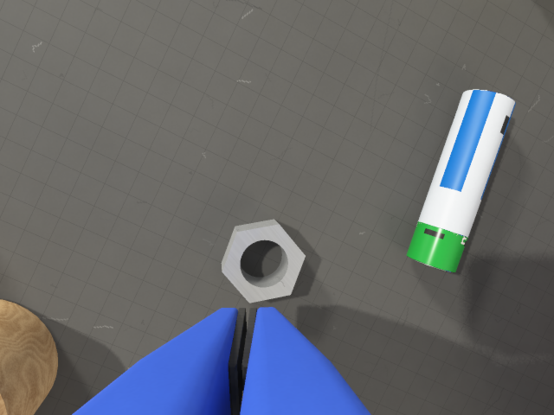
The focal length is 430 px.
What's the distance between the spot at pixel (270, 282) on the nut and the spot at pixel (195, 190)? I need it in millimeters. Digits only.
43
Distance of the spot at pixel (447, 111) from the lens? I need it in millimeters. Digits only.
169
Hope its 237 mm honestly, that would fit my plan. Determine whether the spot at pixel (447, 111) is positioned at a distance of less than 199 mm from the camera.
yep
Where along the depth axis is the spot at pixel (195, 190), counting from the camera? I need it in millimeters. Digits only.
158
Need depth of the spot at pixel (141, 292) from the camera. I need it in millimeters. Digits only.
159
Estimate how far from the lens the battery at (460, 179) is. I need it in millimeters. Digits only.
154
